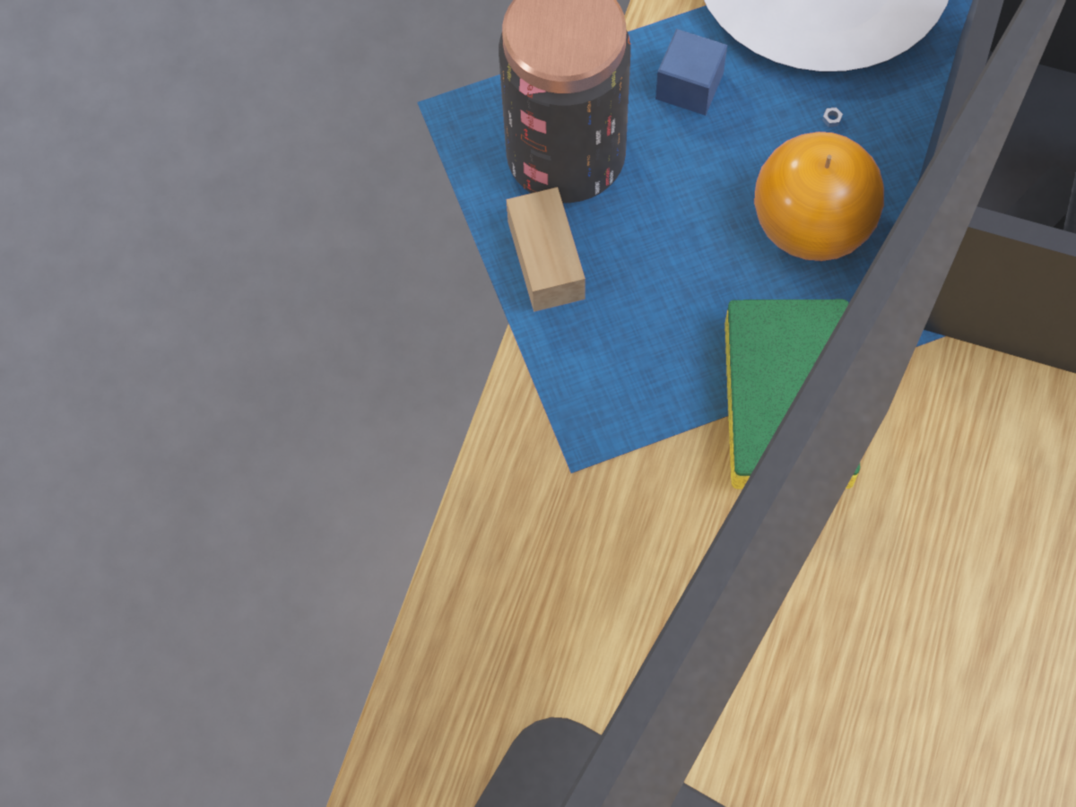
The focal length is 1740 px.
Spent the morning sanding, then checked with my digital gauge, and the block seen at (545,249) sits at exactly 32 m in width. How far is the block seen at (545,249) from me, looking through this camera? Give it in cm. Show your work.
32 m can't be right, so I'll go by the picture.
True span ≈ 3.2 cm
Endpoints: (518, 257), (573, 241)
Span in pixels = √((573 − 518)² + (257 − 241)²) = 57 px
Distance from the camera = focal length × true span / span in pixels = 1740 × 3.2 / 57 = 97.7 cm
